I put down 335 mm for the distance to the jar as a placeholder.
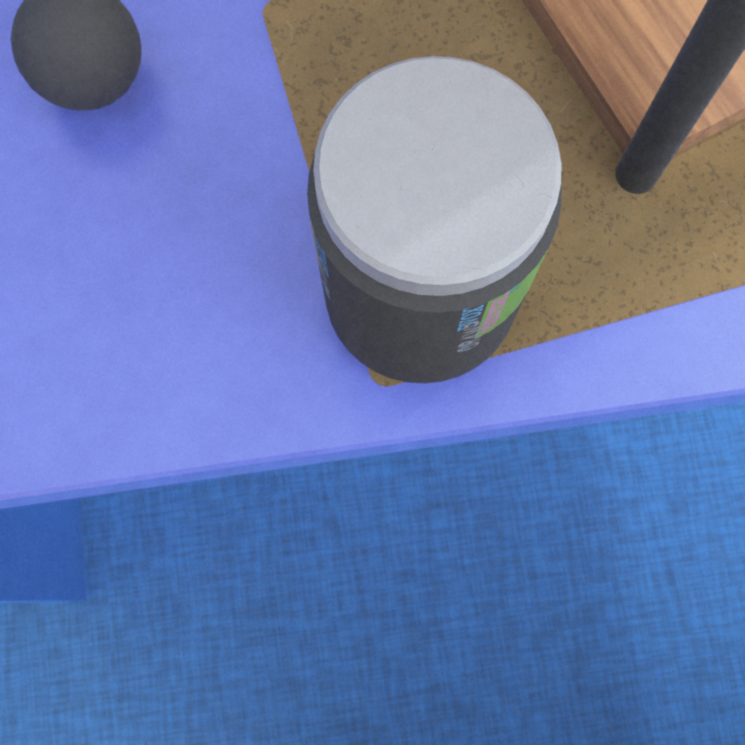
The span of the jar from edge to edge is 83 mm.
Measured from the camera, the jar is 300 mm away.
